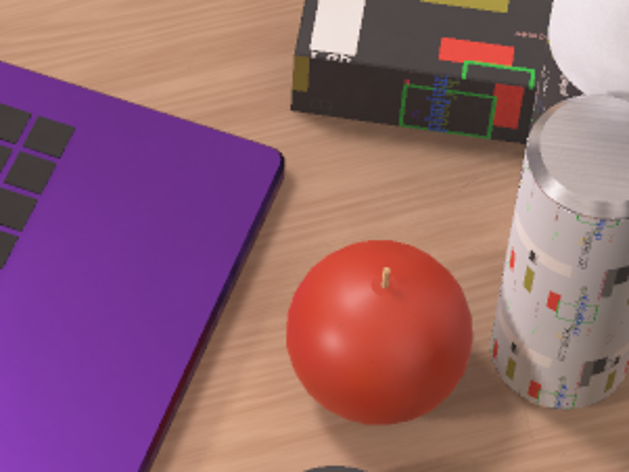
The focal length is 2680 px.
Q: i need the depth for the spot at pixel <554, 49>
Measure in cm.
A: 95.8
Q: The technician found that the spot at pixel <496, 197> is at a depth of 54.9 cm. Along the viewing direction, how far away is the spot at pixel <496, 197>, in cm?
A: 54.9
